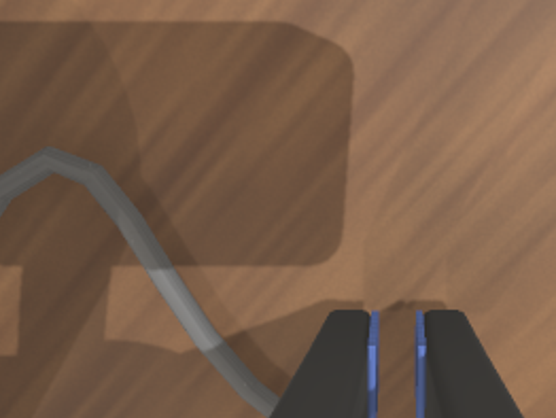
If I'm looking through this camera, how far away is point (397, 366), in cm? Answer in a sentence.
The camera is separated from point (397, 366) by 13.5 cm.
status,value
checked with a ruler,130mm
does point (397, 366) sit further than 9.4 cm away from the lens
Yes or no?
Yes
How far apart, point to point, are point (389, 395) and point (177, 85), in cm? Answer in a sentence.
Measured point to point, point (389, 395) and point (177, 85) are 7.3 cm apart.
